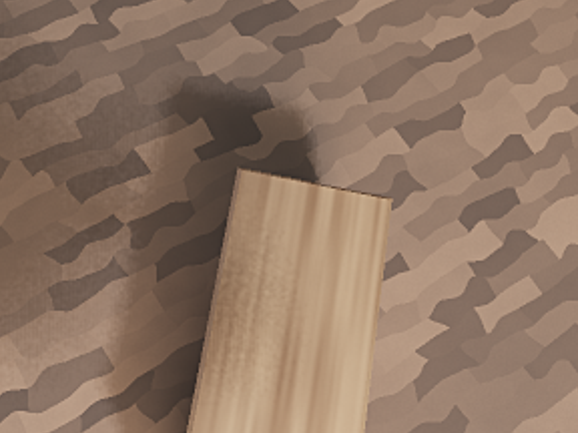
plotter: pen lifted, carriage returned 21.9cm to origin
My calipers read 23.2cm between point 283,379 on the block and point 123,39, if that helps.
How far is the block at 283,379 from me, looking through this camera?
About 27.5cm
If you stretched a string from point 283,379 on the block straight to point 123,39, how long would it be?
23.2cm
